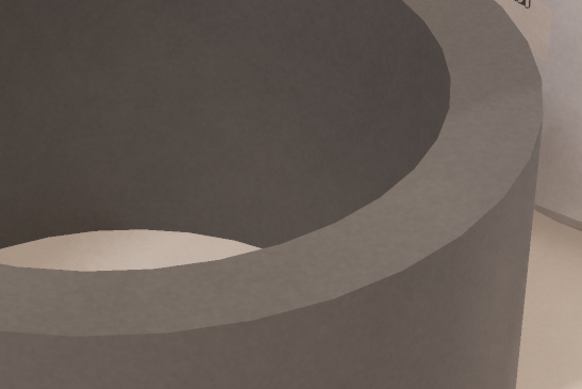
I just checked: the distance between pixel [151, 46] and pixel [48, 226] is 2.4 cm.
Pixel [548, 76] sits 20.6 cm from the camera.
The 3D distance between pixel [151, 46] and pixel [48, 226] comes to 2.4 cm.
